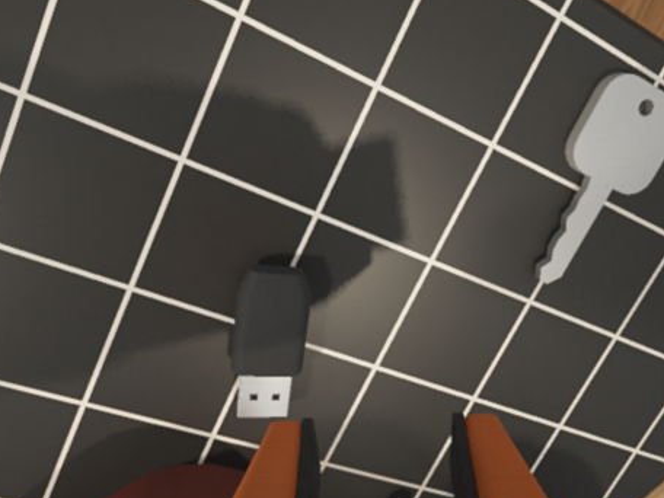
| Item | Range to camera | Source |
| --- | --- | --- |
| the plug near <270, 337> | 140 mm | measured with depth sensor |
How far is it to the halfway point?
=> 70 mm
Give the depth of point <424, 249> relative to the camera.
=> 147 mm
